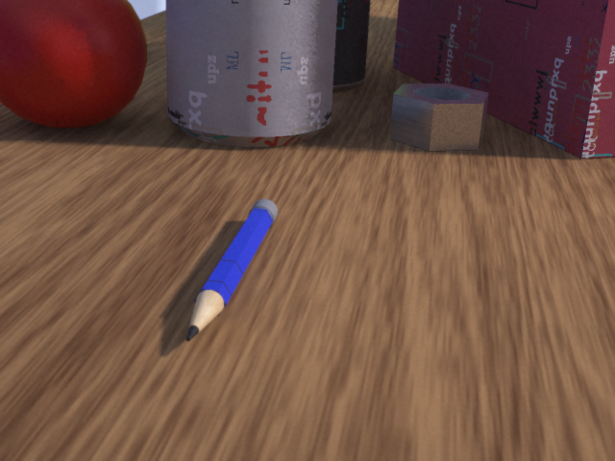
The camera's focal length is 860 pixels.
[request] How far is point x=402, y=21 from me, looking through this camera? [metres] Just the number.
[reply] 0.511
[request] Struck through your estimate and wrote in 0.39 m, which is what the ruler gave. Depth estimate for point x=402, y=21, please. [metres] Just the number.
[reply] 0.39
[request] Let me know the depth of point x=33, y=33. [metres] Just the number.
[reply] 0.252
